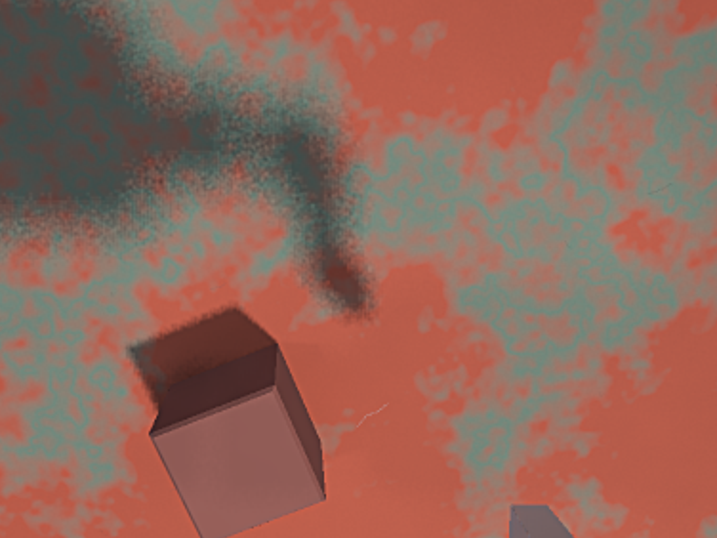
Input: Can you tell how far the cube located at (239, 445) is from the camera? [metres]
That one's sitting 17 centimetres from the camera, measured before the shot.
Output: 0.17 m
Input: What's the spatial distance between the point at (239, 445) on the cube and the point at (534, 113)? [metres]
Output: 0.119 m
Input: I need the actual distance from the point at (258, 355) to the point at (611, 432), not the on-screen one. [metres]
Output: 0.111 m
